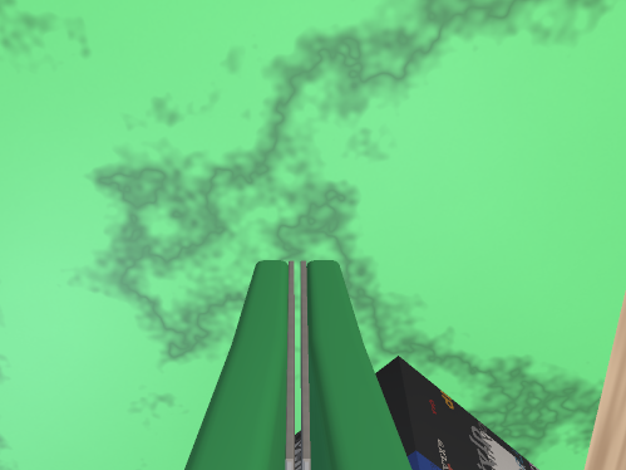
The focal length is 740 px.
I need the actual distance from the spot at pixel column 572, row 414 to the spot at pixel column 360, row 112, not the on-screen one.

10.1cm

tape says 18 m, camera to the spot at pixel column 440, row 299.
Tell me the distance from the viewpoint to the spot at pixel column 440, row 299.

It looks closer to 17.5cm, so I'd double-check that 18 m.

